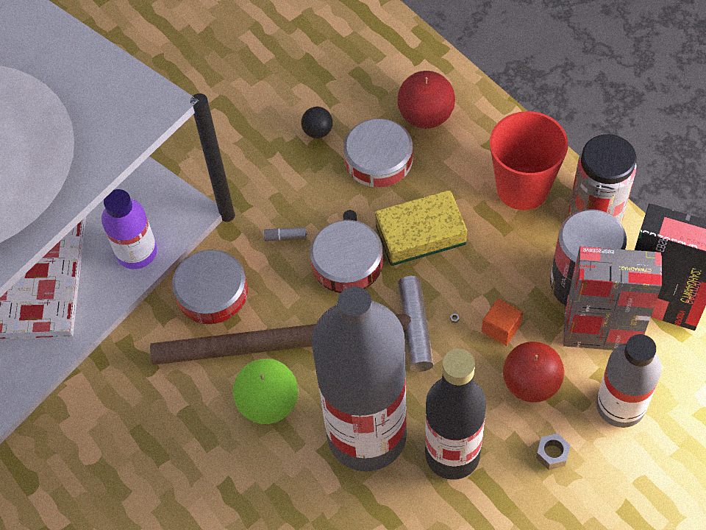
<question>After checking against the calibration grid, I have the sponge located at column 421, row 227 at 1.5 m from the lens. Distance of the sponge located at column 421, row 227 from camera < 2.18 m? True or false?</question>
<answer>True</answer>
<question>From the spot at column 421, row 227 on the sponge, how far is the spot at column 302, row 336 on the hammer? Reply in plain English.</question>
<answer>Straight line: 0.2 m.</answer>
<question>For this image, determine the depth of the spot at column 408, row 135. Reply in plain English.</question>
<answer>The depth is 1.57 m.</answer>
